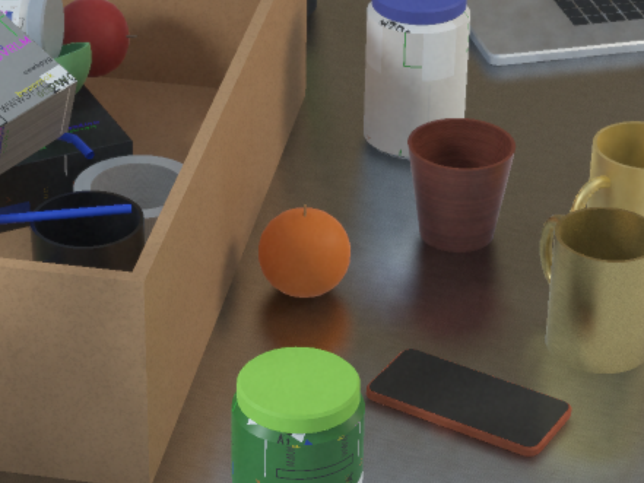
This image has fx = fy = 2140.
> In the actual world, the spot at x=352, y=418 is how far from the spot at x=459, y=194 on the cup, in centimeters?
about 36 cm
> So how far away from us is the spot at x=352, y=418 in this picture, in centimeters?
about 140 cm
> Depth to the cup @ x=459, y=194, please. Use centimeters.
about 172 cm
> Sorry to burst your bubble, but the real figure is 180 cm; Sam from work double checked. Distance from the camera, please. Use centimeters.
180 cm
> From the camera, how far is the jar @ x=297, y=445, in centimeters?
about 145 cm
